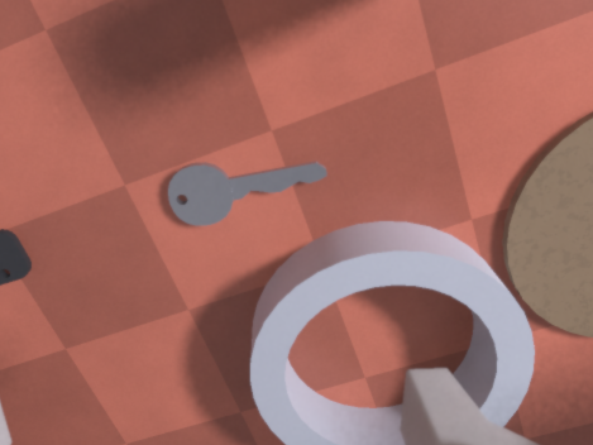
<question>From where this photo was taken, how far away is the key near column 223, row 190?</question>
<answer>approx. 7.2 inches</answer>
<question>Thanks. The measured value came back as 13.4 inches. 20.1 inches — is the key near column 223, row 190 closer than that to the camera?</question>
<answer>yep</answer>
